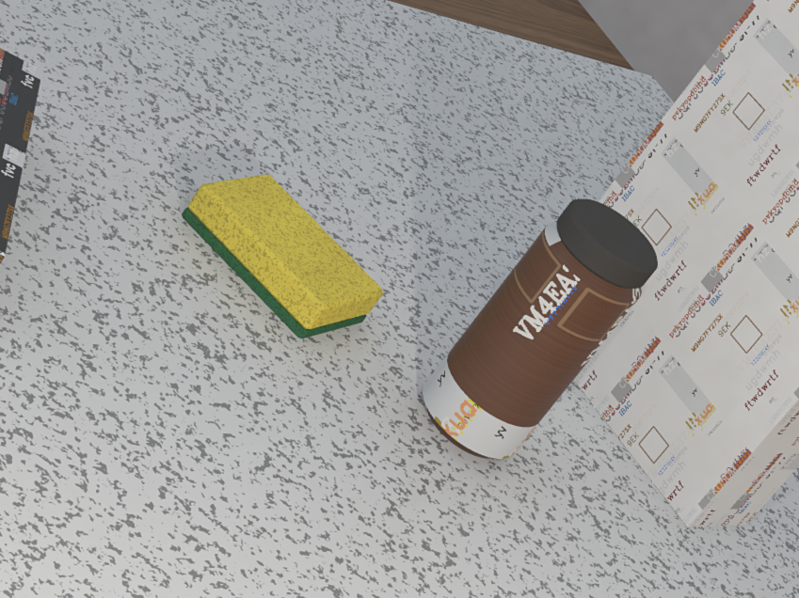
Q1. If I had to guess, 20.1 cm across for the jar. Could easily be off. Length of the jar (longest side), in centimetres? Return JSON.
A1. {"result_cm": 15}

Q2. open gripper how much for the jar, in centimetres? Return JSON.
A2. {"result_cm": 6}

